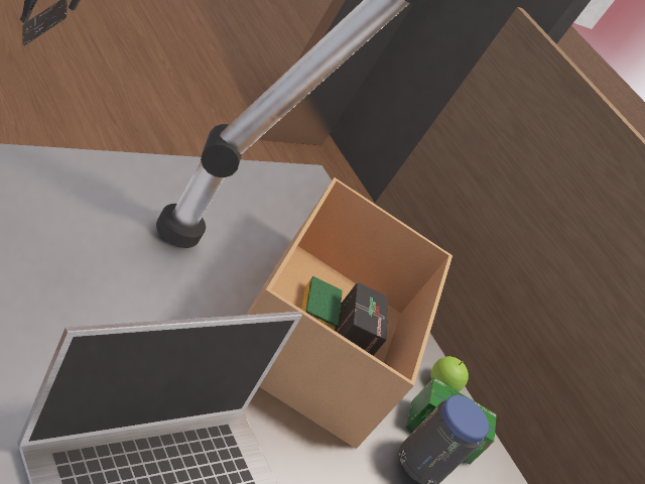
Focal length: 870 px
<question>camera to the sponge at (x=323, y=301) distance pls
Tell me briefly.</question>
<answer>Around 1545mm.</answer>
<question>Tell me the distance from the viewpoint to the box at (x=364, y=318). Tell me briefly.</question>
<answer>Approximately 1487mm.</answer>
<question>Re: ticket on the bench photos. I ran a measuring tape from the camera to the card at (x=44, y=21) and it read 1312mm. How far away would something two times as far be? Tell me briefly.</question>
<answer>That would be 2624mm.</answer>
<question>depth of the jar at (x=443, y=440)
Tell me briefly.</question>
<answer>It's 1332mm away.</answer>
